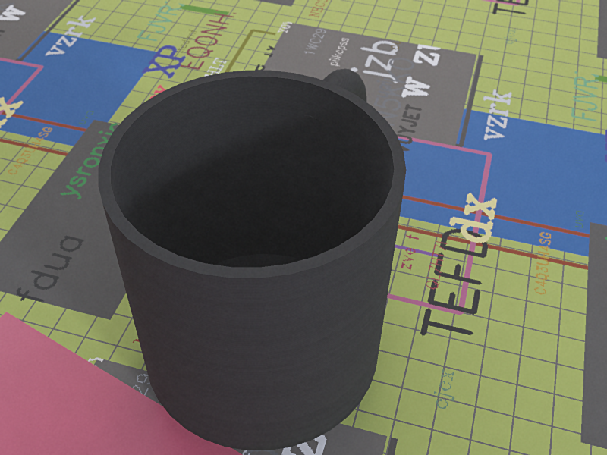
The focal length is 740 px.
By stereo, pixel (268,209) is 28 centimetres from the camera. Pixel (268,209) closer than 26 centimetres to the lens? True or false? False
